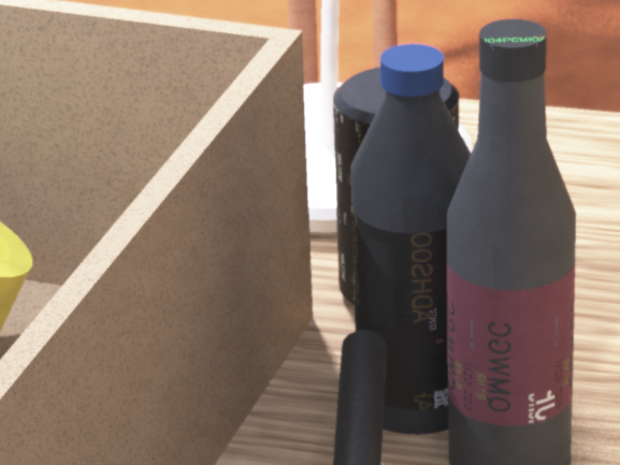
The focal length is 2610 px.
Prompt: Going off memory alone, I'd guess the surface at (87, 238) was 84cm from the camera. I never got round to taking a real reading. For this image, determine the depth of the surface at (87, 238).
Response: The depth is 141.4cm.

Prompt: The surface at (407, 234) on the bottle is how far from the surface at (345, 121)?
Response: They're about 12.4cm apart.

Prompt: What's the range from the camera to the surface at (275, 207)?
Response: It's about 131.9cm away.

